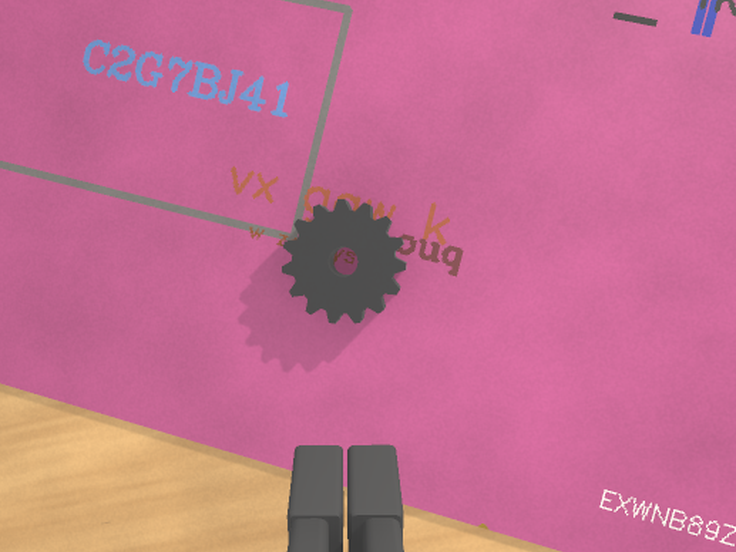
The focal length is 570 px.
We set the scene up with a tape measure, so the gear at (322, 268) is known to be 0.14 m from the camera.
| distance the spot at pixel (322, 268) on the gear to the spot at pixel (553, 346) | 0.06 m |
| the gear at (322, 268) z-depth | 0.14 m |
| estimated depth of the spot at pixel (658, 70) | 0.14 m |
